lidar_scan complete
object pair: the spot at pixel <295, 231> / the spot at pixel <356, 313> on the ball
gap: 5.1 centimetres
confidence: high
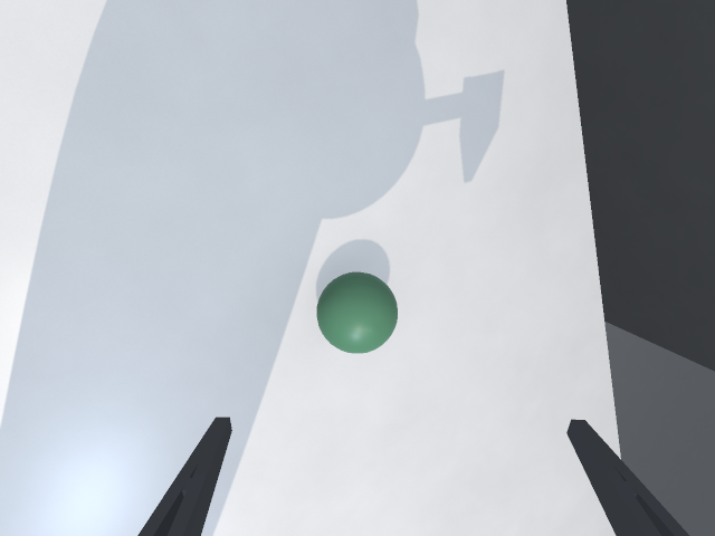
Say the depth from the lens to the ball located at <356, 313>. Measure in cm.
19 centimetres.
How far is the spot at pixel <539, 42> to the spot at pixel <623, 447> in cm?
262.1 centimetres.
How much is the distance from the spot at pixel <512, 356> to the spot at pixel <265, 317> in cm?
17.8 centimetres.
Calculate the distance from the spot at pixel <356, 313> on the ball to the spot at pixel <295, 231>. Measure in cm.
5.1 centimetres.
